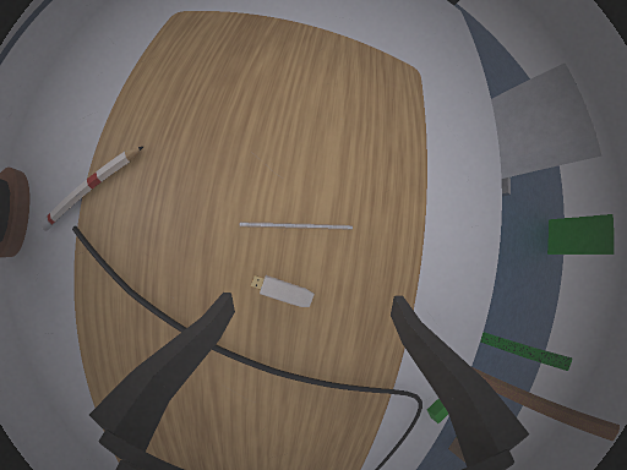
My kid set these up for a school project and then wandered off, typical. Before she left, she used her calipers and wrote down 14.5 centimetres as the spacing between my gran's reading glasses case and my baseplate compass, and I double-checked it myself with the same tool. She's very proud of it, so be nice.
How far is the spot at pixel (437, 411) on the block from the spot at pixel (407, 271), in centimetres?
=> 18.7
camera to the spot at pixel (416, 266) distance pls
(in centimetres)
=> 18.6
